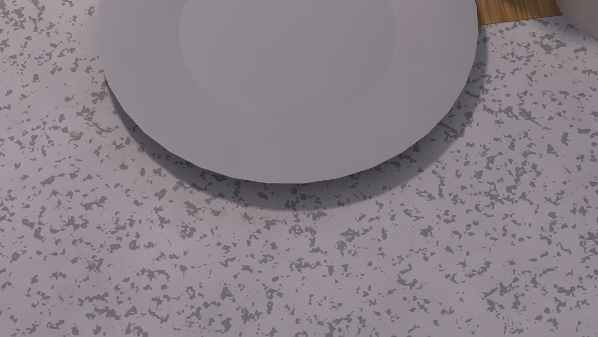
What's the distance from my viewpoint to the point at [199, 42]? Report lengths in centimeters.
About 95.5 centimeters.

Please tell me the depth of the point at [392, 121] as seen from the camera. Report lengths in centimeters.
About 91.2 centimeters.

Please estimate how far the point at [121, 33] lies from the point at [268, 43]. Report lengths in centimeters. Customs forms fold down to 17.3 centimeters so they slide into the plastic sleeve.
About 10.1 centimeters.

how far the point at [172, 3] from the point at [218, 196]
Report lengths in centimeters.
About 15.5 centimeters.

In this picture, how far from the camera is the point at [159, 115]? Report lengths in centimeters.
About 91.3 centimeters.

